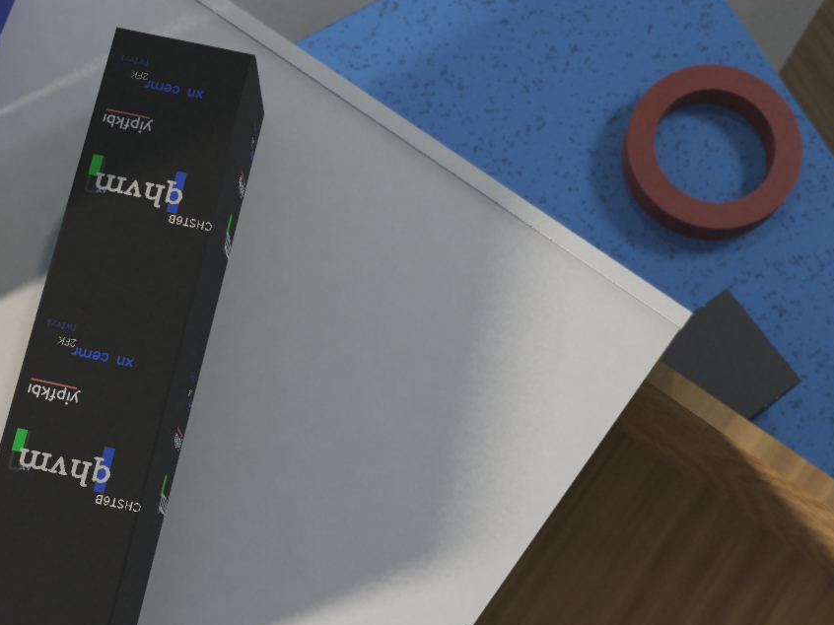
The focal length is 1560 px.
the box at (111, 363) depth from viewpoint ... 42.2 cm
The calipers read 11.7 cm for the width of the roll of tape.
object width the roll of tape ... 11.7 cm
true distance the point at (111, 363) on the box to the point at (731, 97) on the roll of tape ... 71.5 cm
